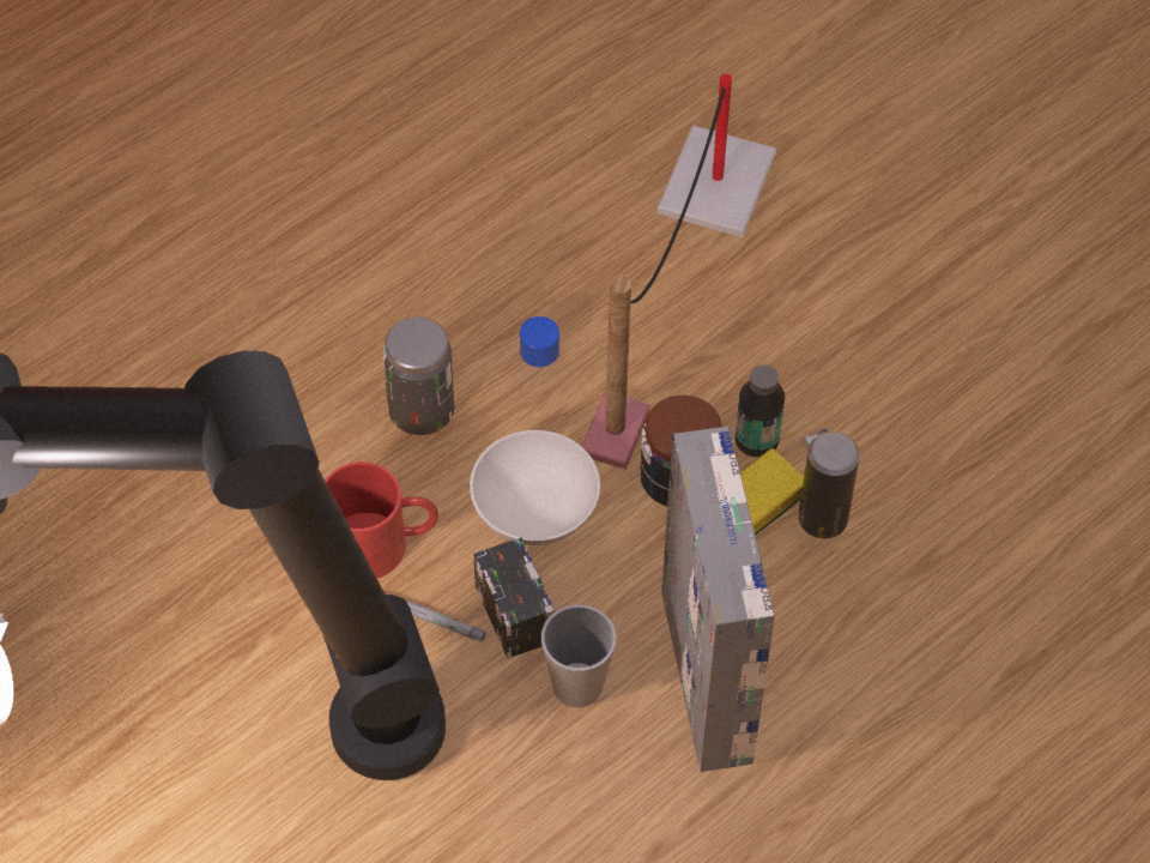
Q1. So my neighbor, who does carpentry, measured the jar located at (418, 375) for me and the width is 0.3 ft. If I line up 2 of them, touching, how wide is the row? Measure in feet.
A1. 0.6 ft

